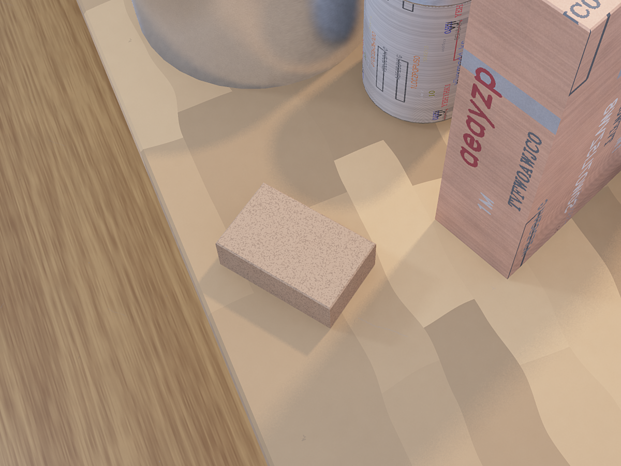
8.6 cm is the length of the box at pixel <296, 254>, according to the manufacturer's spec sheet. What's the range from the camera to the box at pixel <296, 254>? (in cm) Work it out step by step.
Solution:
True size = 8.6 cm, as given
Edges: (236, 217), (357, 288)
Size in pixels = sqrt((357 - 236)**2 + (288 - 217)**2) = 140 px
Focal length ~ 950 px
Distance from the camera = focal length * true size / size in pixels = 950 * 8.6 / 140 = 58.4 cm
